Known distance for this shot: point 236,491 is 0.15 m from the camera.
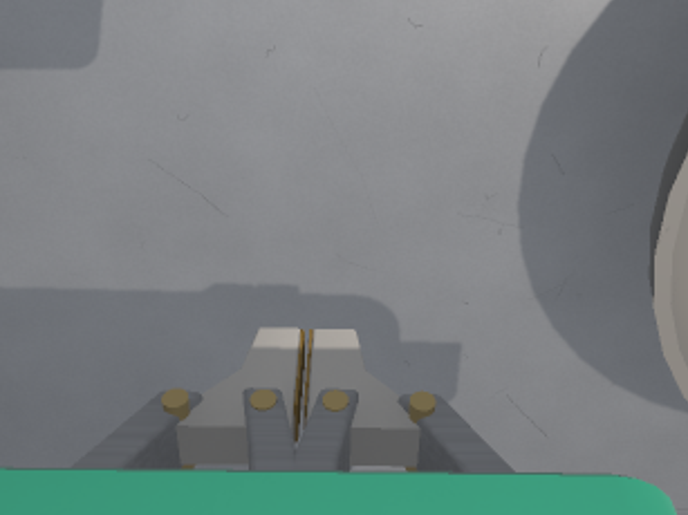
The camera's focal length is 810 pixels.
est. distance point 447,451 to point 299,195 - 0.095 m.
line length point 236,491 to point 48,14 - 0.143 m.
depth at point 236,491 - 0.15 m.
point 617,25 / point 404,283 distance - 0.106 m.
